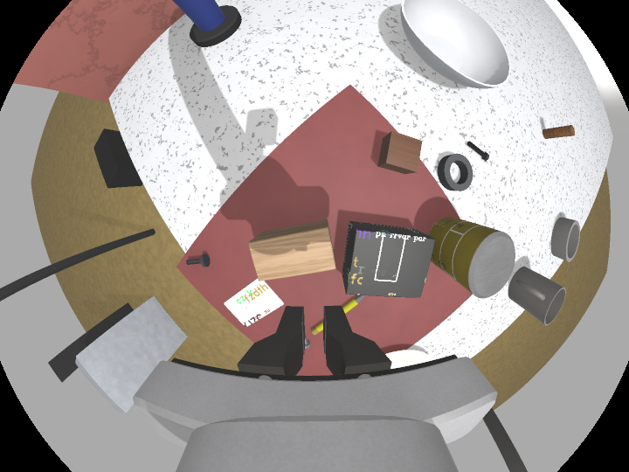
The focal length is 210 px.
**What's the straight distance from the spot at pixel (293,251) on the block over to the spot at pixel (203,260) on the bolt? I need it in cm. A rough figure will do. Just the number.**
15

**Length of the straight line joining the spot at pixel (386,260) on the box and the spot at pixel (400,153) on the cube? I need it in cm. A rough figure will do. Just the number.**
12

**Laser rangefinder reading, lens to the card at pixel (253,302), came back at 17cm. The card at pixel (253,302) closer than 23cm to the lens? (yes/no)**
Yes.

